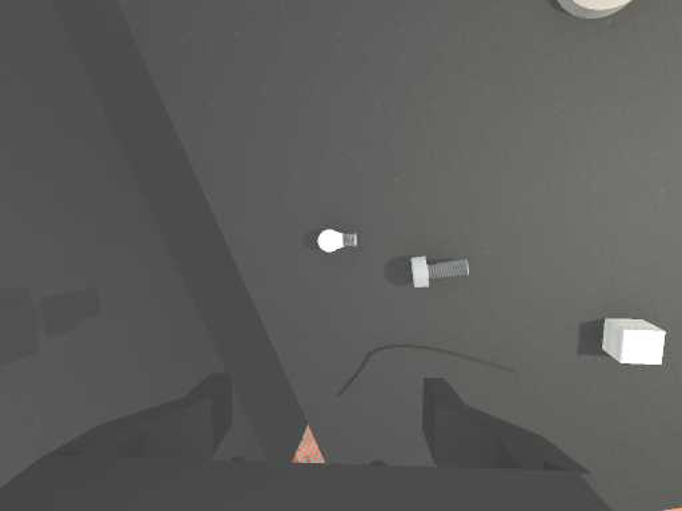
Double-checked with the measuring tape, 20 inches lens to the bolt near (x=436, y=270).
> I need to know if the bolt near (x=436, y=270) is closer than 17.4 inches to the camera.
Nope.
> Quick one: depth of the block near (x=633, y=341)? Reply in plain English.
The range from the camera to the block near (x=633, y=341) is 18 inches.
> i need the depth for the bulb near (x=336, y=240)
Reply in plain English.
The distance between the lens and the bulb near (x=336, y=240) is 20.9 inches.
